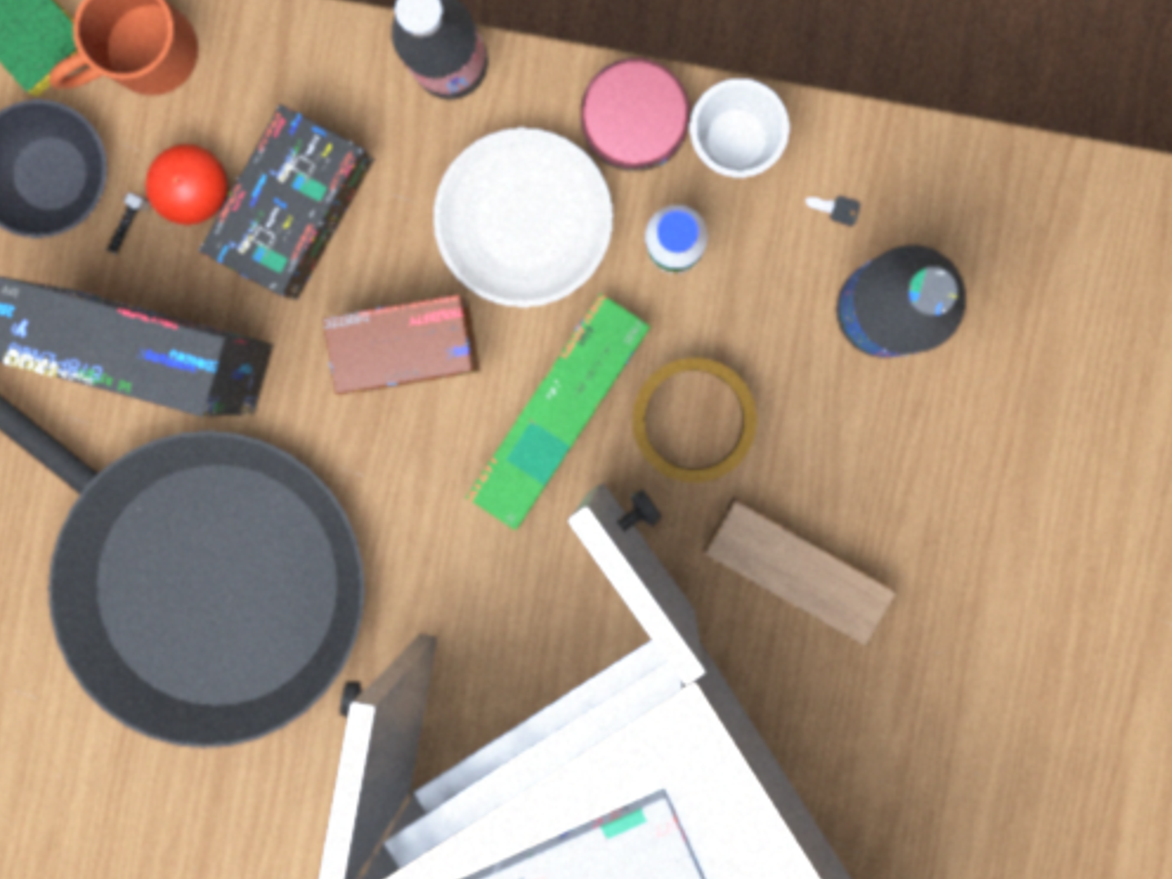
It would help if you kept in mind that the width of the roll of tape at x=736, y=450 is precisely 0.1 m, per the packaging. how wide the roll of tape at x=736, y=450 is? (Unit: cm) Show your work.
Actual size ≈ 10.0 cm (as stated)
Answer: 10.0 cm
